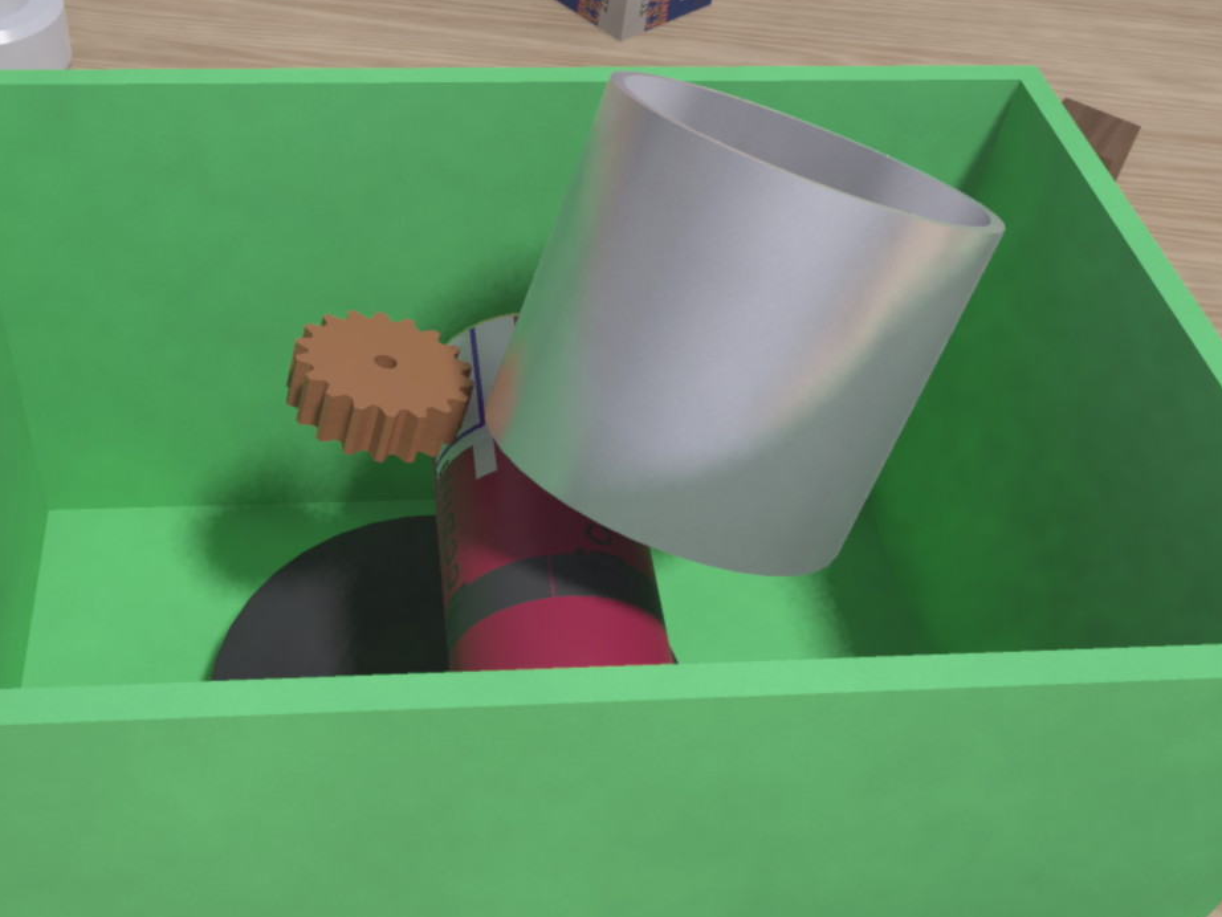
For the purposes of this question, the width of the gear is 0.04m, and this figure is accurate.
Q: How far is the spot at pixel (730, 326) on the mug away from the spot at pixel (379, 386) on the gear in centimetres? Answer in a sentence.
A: Between the spot at pixel (730, 326) on the mug and the spot at pixel (379, 386) on the gear, the distance is 9 cm.
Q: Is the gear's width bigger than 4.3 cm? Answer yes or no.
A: No
